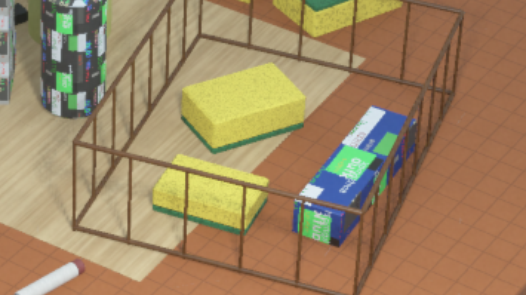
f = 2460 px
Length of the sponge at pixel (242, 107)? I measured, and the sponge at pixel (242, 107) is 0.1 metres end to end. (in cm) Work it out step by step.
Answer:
True size = 10.0 cm, as given
So the length is 10.0 cm.
